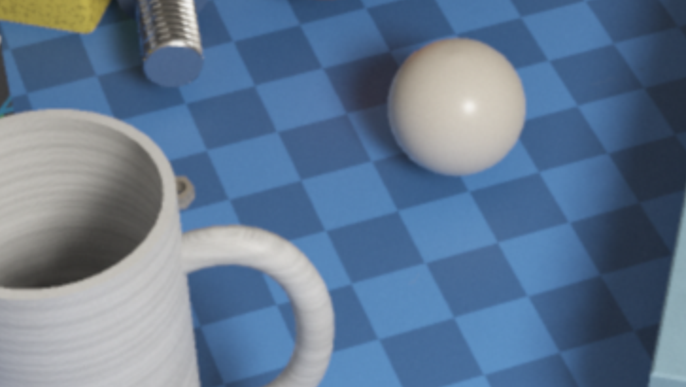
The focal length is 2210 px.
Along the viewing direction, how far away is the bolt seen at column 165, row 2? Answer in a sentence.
It's roughly 28.4 inches from the lens.
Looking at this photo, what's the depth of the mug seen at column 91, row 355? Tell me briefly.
21 inches, roughly.
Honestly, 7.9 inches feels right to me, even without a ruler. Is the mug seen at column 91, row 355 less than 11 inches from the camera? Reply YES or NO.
NO.
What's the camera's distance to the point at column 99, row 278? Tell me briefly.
About 20.4 inches.
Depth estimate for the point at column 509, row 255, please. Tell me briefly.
26.4 inches.
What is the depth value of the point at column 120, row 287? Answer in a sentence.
It's 20.6 inches away.
